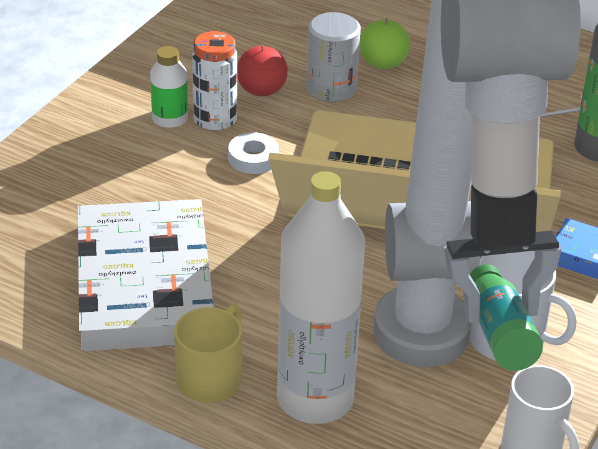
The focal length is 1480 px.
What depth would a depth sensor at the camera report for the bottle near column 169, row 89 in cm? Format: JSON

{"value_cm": 204.3}

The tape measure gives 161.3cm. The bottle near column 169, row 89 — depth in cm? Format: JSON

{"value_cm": 161.3}

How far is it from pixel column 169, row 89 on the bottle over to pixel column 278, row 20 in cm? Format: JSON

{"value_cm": 26.1}

